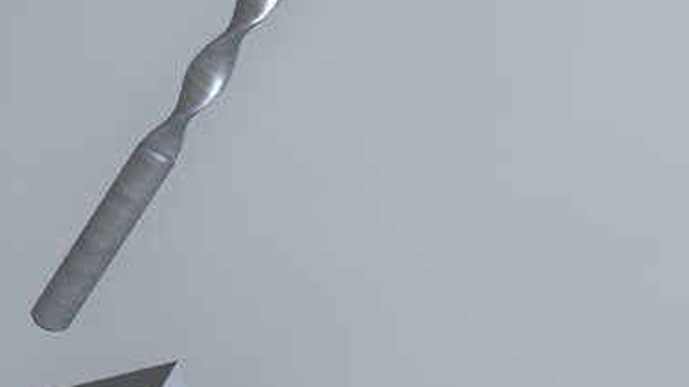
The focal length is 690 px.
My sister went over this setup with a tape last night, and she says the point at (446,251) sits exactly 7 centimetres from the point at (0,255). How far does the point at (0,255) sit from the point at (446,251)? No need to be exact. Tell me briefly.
You said it's 7 centimetres.
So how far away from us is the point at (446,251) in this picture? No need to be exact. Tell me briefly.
Depth: 11 centimetres.
